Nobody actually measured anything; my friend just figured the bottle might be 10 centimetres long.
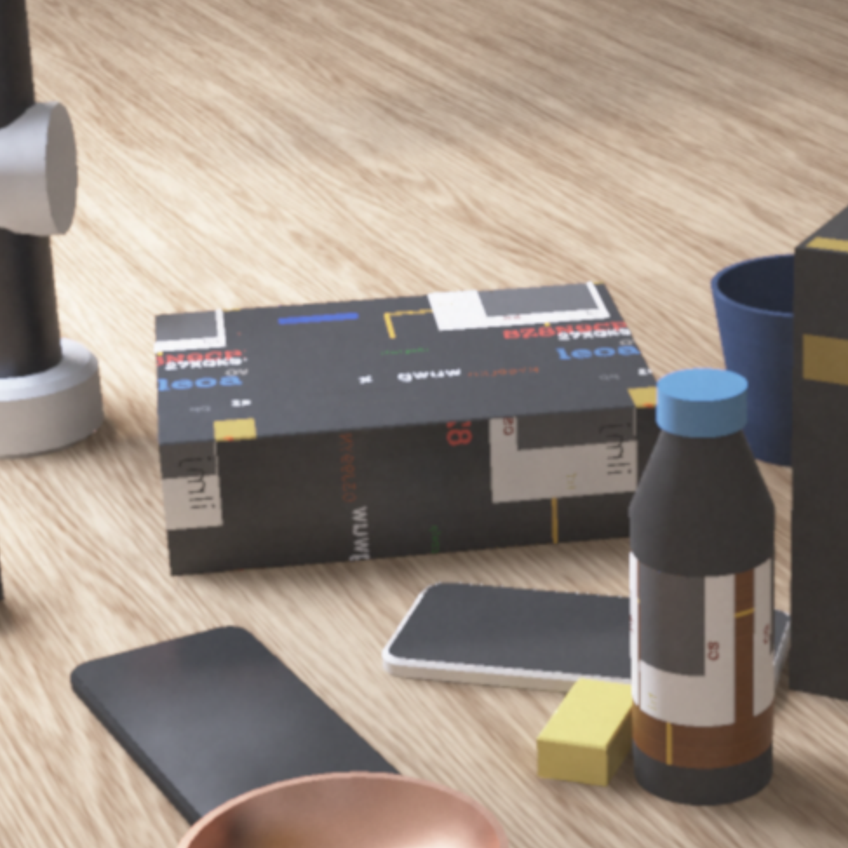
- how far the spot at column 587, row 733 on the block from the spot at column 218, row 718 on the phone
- around 14 centimetres
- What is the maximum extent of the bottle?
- around 15 centimetres
